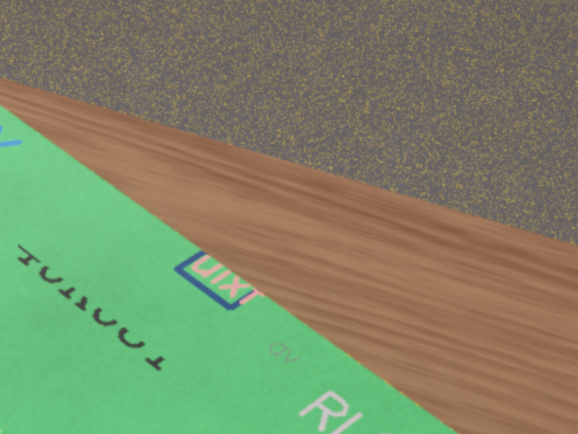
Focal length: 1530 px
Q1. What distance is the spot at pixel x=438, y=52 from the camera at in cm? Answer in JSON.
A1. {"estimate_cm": 175.7}

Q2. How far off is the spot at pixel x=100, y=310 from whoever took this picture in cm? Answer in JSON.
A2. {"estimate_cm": 23}

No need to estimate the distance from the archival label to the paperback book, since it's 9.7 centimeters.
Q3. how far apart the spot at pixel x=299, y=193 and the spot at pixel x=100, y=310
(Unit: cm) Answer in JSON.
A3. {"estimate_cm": 8.4}

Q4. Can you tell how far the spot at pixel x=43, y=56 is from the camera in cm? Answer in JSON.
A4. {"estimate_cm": 174.6}

